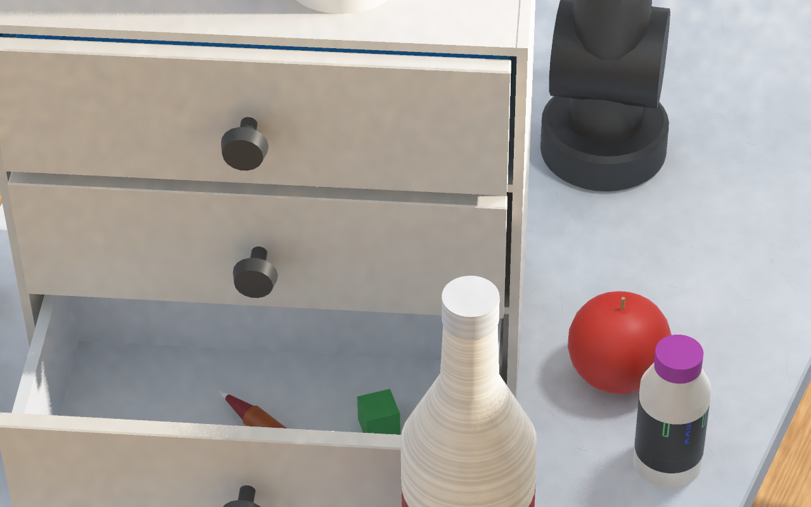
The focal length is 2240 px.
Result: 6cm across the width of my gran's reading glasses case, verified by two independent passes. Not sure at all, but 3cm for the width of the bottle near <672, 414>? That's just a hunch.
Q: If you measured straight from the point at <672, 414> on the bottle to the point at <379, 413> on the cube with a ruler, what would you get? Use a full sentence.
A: The Euclidean distance from the point at <672, 414> on the bottle to the point at <379, 413> on the cube measures 19cm.
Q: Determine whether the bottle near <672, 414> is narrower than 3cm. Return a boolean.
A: False
